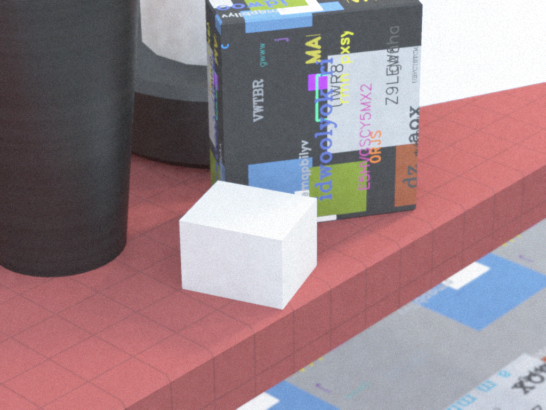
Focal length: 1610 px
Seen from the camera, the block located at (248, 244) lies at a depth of 537 millimeters.
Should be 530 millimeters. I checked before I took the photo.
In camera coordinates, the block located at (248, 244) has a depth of 530 millimeters.
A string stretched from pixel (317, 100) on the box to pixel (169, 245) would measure 74 millimeters.
